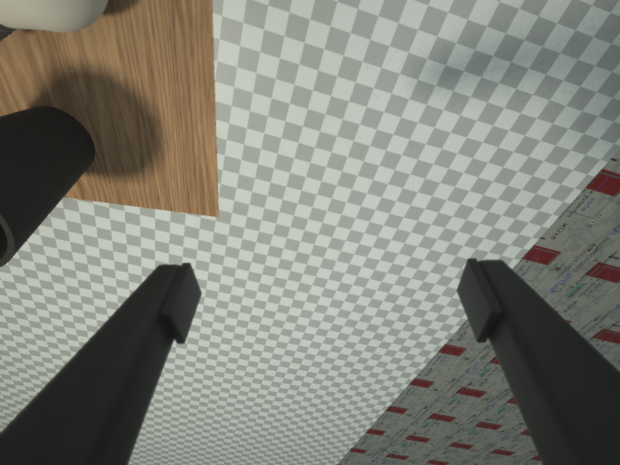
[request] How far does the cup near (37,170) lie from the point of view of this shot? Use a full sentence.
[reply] The depth of the cup near (37,170) is 18 centimetres.
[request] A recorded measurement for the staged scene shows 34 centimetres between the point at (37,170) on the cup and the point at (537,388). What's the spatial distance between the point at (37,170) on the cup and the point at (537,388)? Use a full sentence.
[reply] As the crow flies, the point at (37,170) on the cup to the point at (537,388) is 34 centimetres.
